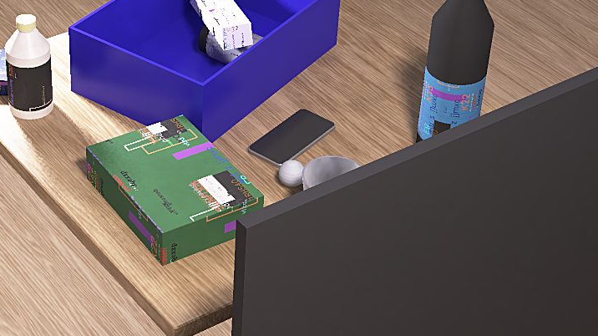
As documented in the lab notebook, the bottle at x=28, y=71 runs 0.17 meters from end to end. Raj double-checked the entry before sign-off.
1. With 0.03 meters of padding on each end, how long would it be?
0.23 meters
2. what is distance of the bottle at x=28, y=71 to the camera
2.23 meters
